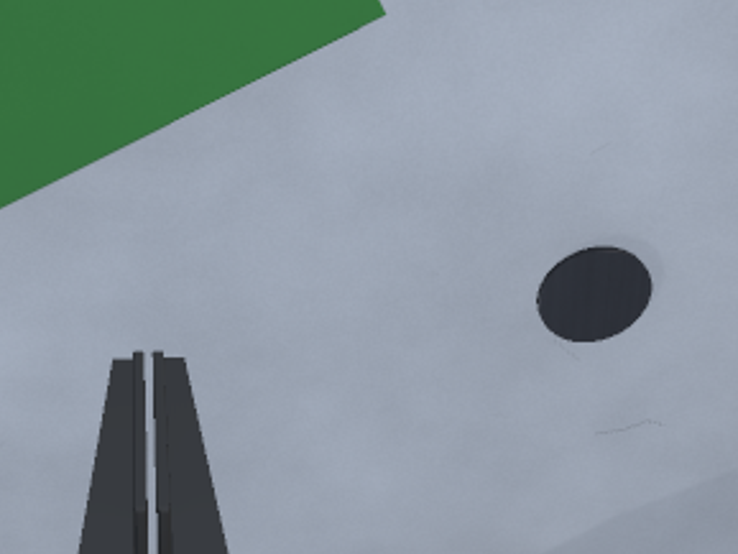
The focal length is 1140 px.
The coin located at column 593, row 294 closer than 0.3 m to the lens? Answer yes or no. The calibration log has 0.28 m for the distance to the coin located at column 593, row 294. Yes
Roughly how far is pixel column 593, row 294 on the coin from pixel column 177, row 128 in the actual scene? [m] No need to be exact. 0.11
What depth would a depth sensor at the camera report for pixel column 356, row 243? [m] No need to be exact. 0.26
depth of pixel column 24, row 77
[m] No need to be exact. 0.19
